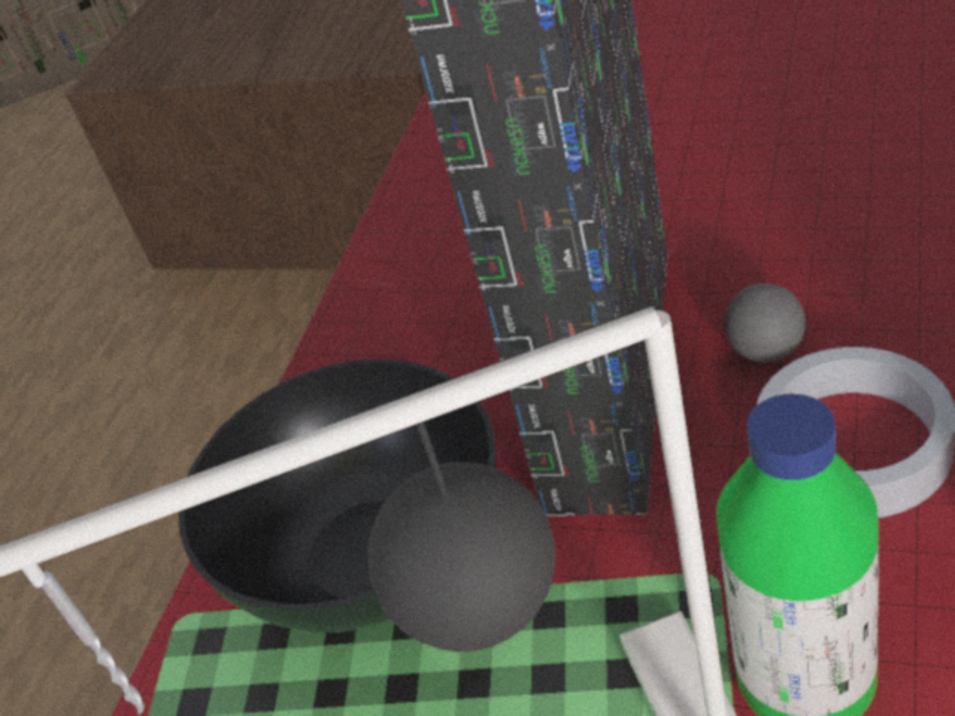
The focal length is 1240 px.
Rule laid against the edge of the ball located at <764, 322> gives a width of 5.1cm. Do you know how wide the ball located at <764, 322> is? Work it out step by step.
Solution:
Real size ≈ 5.1 cm (given)
There's nothing to calculate: the width is 5.1 cm.
